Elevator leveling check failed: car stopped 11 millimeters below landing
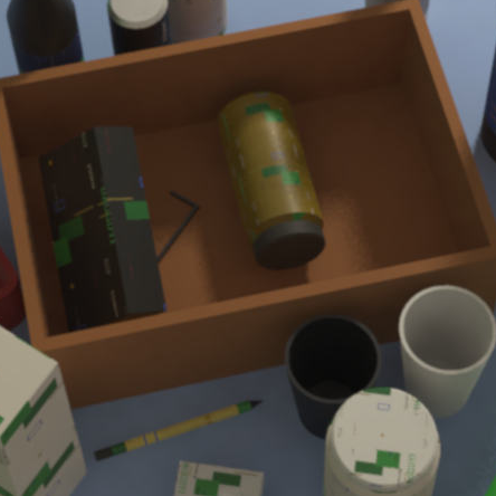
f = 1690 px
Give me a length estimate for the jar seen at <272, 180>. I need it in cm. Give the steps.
Depth: about 146.9 cm
Edge pixels: (246, 93), (295, 267)
Size in pixels = sqrt((295 - 246)^2 + (267 - 93)^2) = 181 px
Physical size = depth * size in pixels / focal length = 146.9 * 181 / 1690 = 15.7 cm
